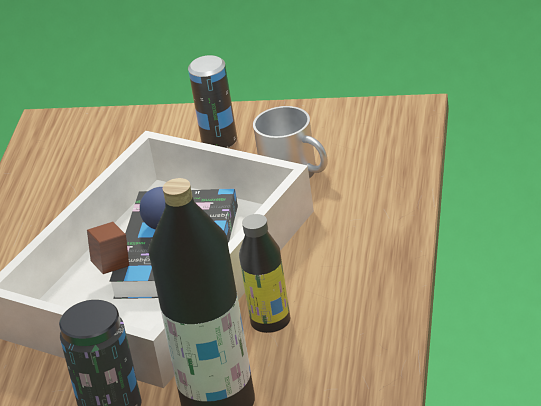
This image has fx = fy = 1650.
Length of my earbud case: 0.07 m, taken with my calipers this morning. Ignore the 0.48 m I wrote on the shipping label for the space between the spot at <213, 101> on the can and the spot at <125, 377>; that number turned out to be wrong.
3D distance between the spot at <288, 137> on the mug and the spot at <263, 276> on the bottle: 0.31 m.
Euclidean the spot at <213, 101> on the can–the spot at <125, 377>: 0.56 m.
